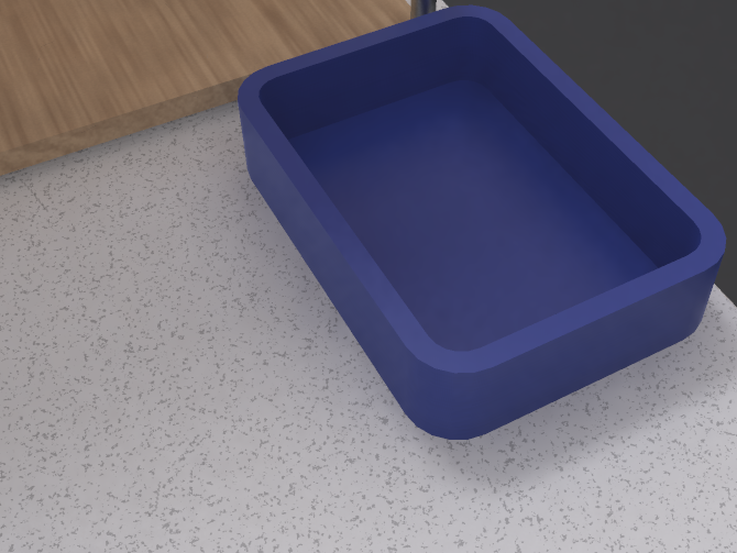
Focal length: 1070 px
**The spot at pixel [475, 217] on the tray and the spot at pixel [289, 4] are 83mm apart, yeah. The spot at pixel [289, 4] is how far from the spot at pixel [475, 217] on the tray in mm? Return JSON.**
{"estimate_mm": 83}

